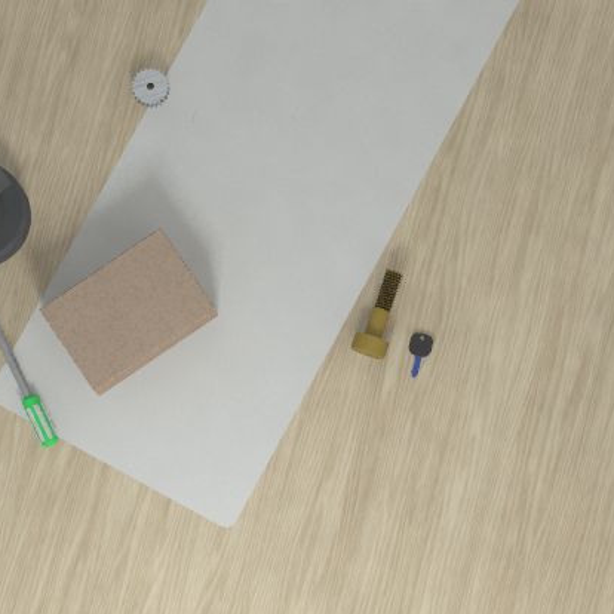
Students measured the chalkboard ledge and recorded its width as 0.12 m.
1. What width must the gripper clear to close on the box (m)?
0.12 m
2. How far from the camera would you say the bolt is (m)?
1.71 m
